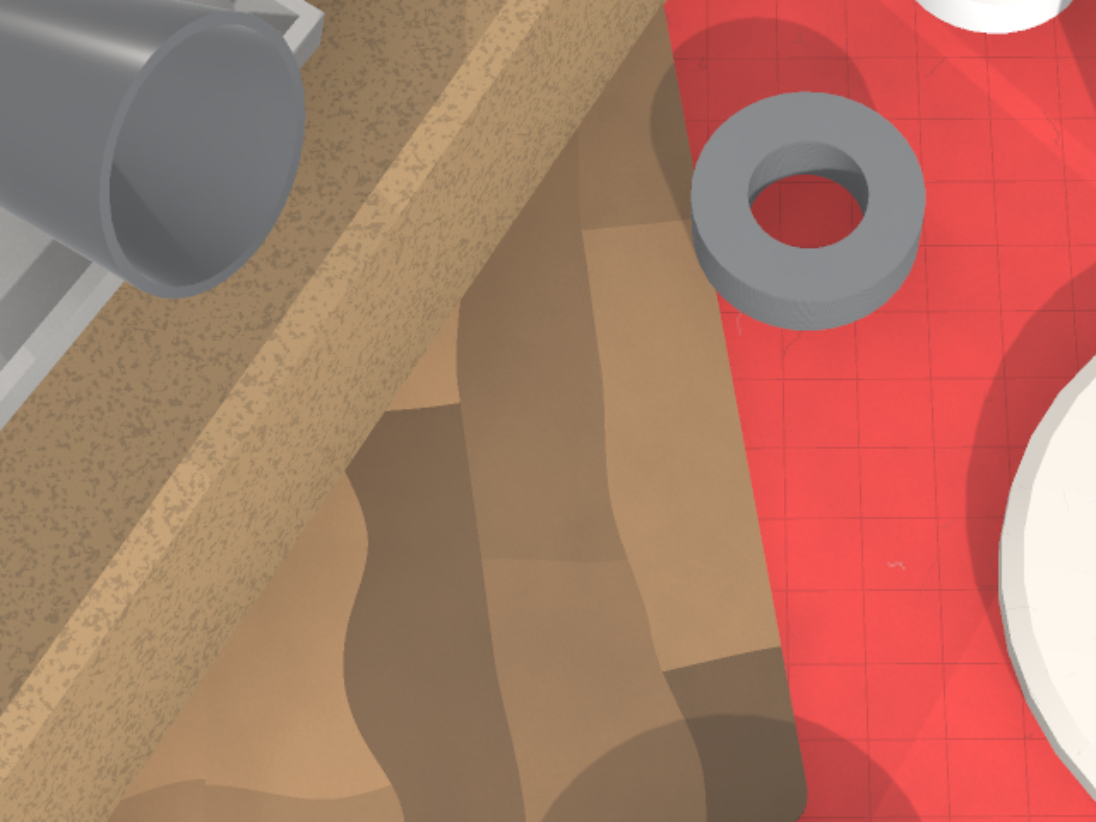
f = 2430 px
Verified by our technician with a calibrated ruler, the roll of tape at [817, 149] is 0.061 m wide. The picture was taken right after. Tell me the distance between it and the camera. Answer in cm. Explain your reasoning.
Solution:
Physical size ≈ 6.1 cm, as given
Endpoints: (692, 211), (923, 211)
Size in the image = 923 − 692 = 231 px
Distance = focal length × physical size ÷ size in the image = 2430 × 6.1 ÷ 231 = 64.2 cm
